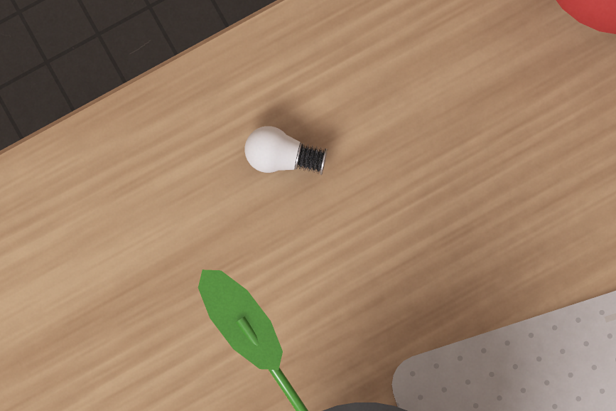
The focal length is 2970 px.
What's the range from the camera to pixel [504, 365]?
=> 1257mm
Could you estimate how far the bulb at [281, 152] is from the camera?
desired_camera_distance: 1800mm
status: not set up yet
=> 1255mm
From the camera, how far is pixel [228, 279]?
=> 1108mm
